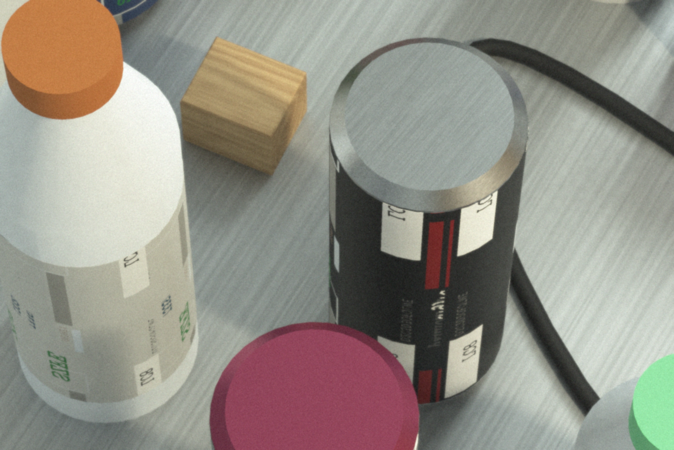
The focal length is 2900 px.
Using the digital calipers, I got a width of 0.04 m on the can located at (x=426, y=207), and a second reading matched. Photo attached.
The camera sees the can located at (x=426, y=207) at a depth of 0.581 m.
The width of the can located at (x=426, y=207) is 0.04 m.
